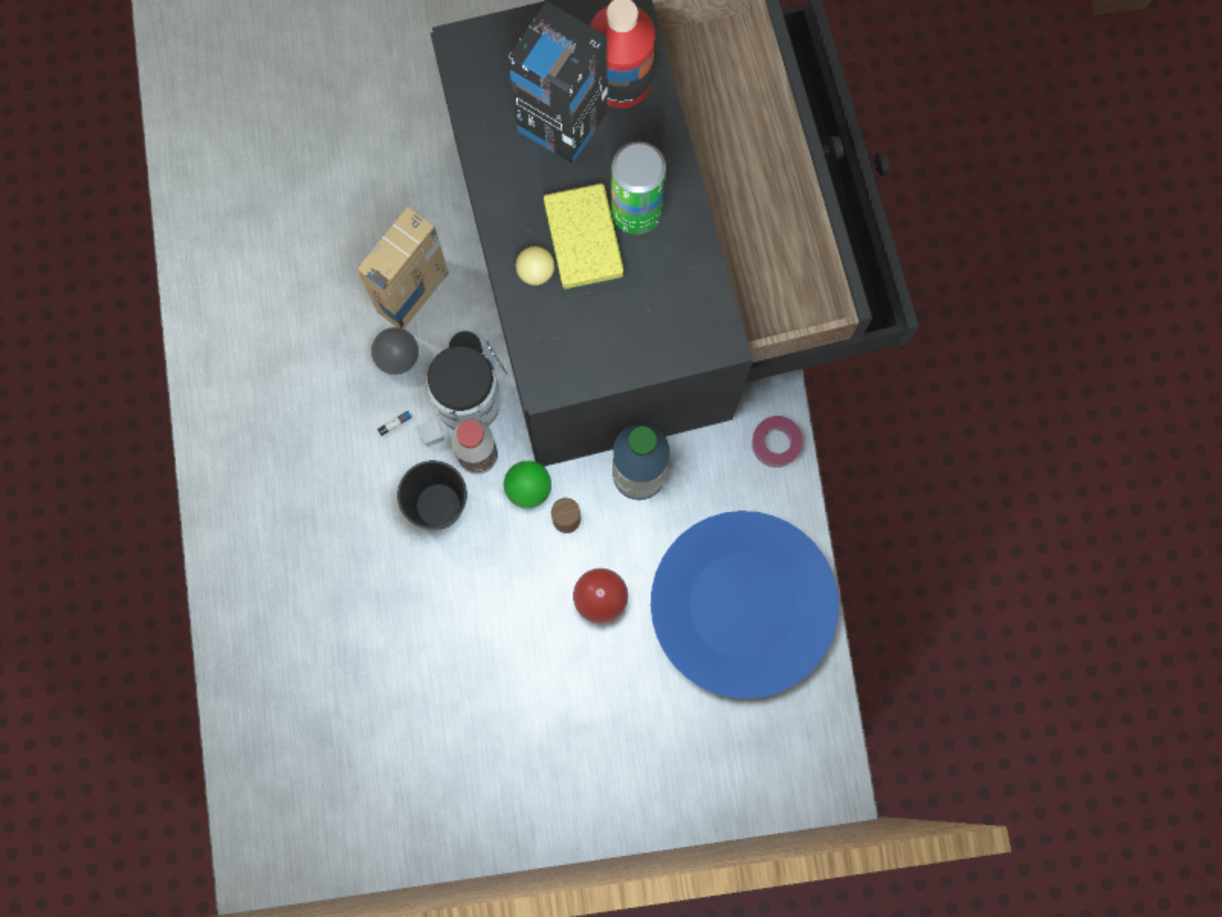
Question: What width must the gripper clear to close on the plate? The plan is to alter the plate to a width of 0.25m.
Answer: 0.22m.

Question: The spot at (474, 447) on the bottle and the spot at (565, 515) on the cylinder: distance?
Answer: 0.14m.

